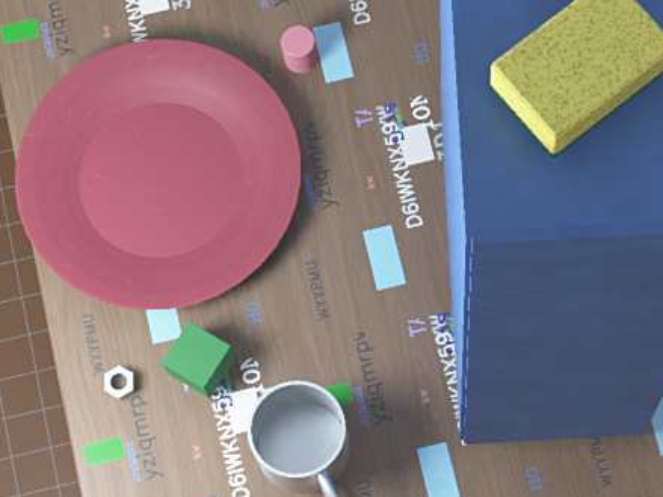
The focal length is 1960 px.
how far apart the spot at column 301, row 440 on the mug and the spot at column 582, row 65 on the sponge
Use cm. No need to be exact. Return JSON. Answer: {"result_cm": 69}
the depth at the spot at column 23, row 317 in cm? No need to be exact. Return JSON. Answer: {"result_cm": 245}
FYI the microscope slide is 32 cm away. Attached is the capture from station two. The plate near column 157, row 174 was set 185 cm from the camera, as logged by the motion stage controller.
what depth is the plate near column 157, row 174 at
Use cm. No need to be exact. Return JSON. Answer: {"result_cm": 185}
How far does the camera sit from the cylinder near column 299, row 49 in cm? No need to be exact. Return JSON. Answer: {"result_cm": 184}
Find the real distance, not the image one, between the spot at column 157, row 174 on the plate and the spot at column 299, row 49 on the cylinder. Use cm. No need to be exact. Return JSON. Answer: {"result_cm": 18}
